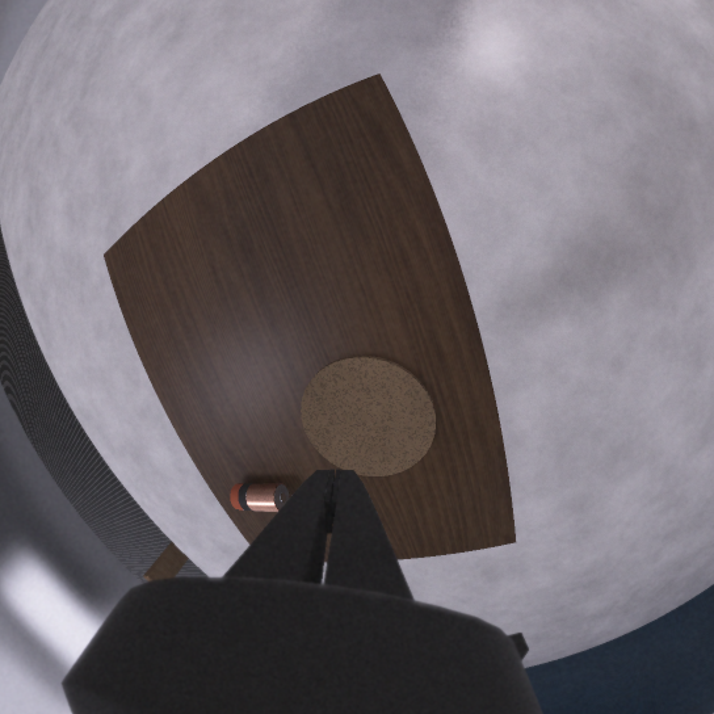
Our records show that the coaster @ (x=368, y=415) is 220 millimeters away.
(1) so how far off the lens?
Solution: 220 millimeters
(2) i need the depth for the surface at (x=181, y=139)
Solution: 186 millimeters
